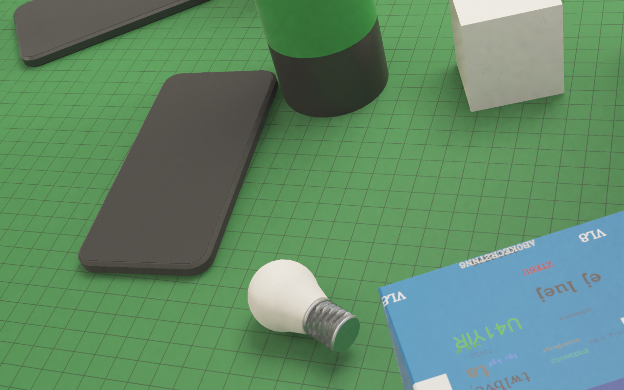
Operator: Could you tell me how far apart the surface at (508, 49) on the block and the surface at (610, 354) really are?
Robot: 0.199 m
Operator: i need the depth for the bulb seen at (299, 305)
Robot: 0.355 m
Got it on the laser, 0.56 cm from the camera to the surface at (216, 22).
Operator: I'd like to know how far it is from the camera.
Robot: About 0.56 m, going by the photo. Is 0.56 cm a typo?
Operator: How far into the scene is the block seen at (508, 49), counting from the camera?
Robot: 0.424 m
